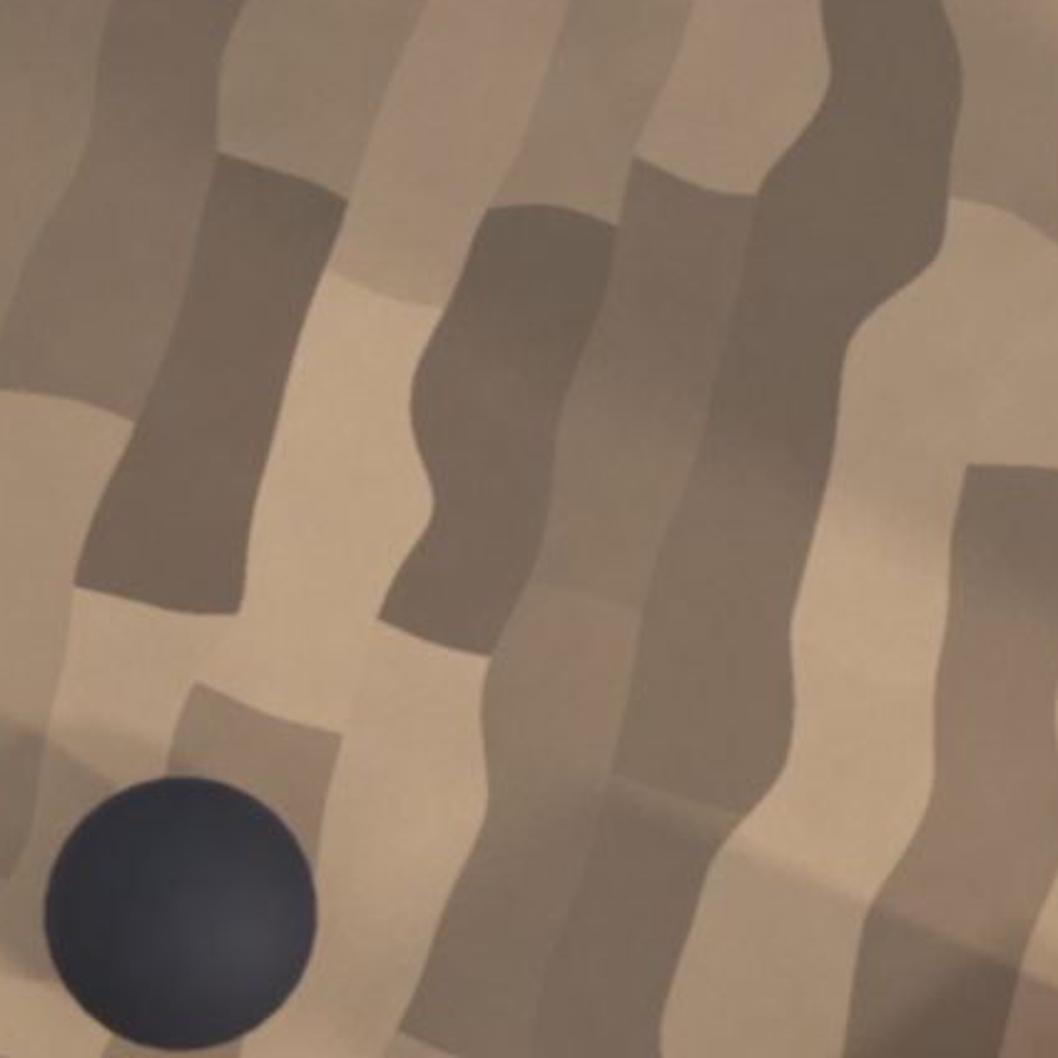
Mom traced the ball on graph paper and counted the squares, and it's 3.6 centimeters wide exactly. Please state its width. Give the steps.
True span = 3.6 cm, as given
There's nothing to calculate: the width is 3.6 cm.
